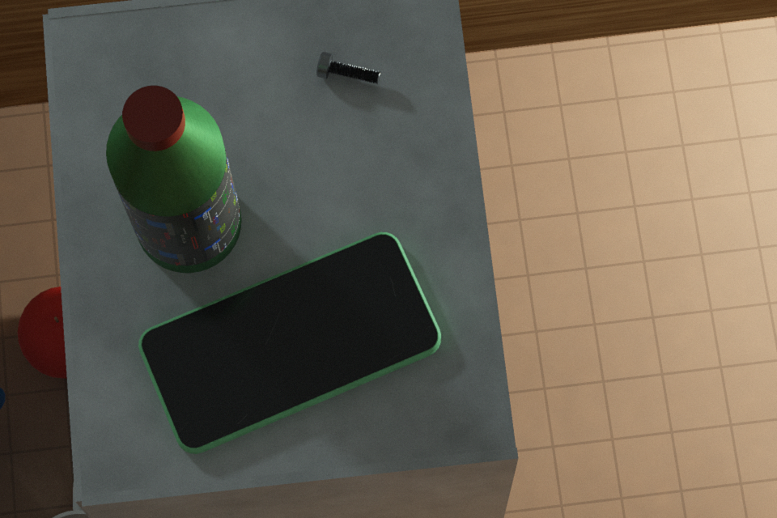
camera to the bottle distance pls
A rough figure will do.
Around 108 cm.
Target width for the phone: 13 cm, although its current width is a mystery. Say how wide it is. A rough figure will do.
Approximately 8 cm.
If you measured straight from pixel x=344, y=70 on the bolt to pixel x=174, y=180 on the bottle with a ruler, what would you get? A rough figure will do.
About 19 cm, straight-line.
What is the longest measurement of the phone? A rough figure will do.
Looks like 16 cm.
